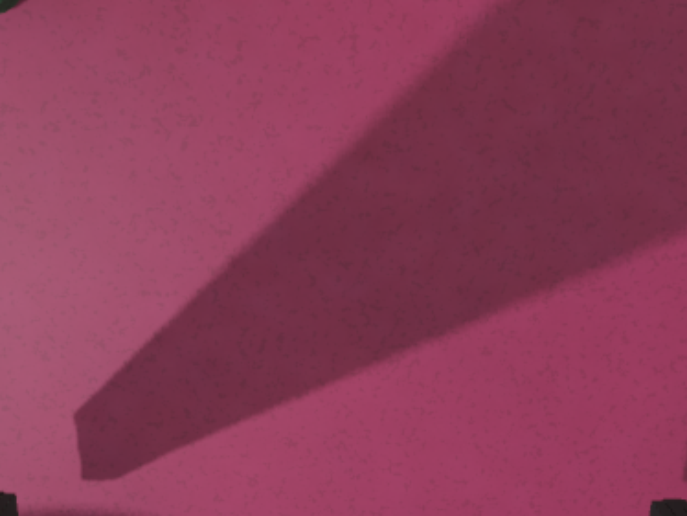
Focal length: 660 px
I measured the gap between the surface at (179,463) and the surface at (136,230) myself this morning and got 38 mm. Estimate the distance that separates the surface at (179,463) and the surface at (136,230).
38 mm
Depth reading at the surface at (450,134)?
89 mm
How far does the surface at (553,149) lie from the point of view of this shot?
90 mm
